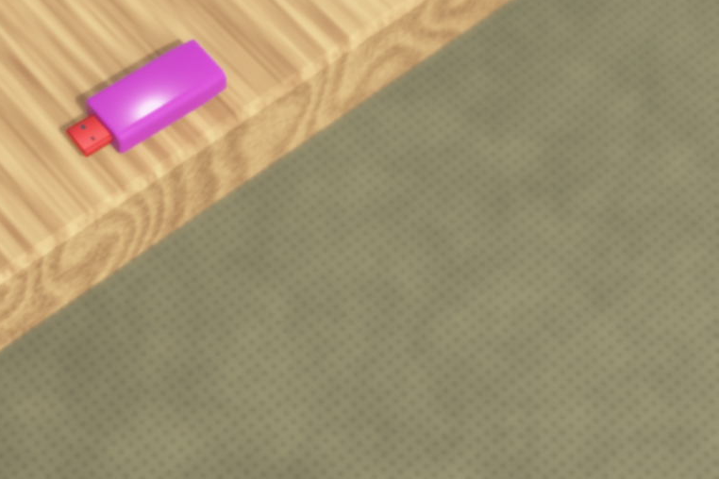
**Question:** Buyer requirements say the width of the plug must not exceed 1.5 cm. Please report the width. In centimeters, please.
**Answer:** About 1.4 cm

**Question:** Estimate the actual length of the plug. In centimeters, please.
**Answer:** About 3.6 cm

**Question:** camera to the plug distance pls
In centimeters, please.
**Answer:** About 33.9 cm

